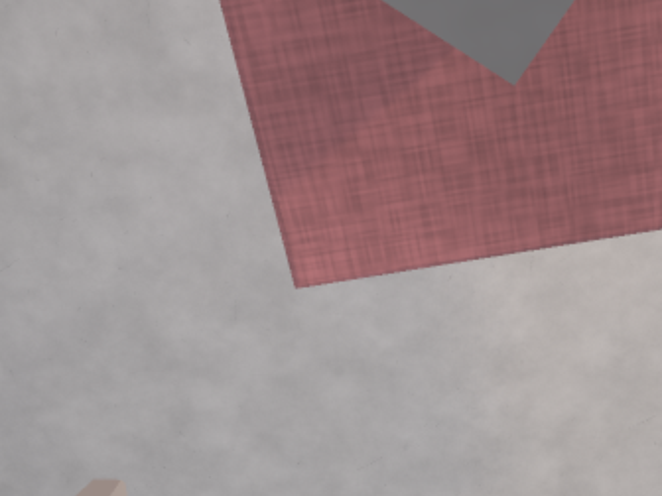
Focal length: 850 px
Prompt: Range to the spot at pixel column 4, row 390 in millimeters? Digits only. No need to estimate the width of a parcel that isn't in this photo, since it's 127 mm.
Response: 1053

